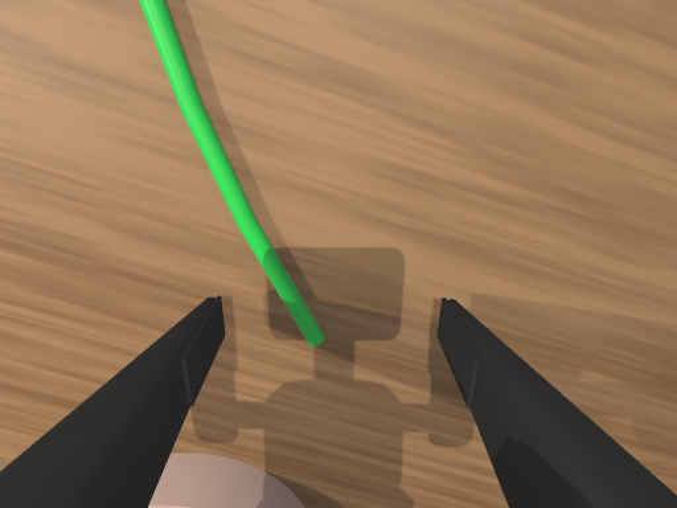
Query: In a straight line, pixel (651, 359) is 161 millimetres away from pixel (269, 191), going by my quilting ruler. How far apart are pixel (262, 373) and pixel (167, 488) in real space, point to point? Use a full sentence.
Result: The distance from pixel (262, 373) to pixel (167, 488) is 64 millimetres.
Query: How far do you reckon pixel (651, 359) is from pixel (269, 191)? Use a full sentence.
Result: Taking depth into account, pixel (651, 359) and pixel (269, 191) are 161 millimetres apart.
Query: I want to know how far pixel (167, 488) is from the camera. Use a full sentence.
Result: The distance from the camera to pixel (167, 488) is 160 millimetres.
